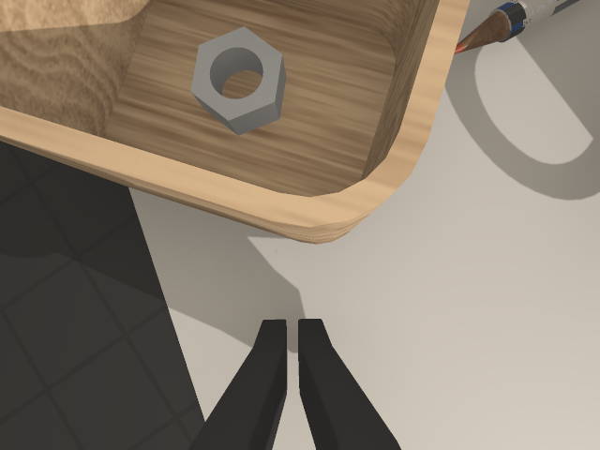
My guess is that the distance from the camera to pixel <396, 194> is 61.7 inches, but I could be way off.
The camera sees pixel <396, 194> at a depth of 5.8 inches.
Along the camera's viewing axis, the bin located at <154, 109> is 6 inches out.
